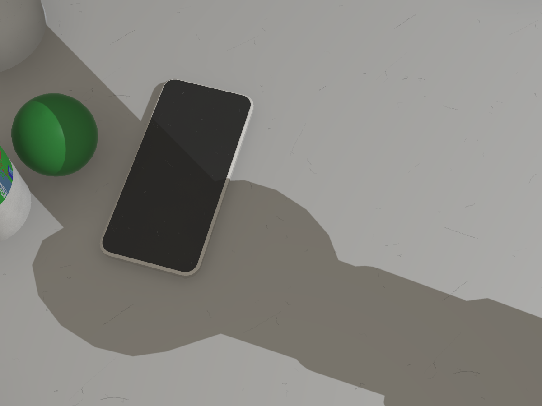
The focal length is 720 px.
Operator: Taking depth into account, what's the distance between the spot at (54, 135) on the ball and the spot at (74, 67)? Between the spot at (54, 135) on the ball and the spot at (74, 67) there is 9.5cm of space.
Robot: From what you told me, 9.5cm.
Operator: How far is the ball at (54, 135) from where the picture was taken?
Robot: Depth: 42.7cm.
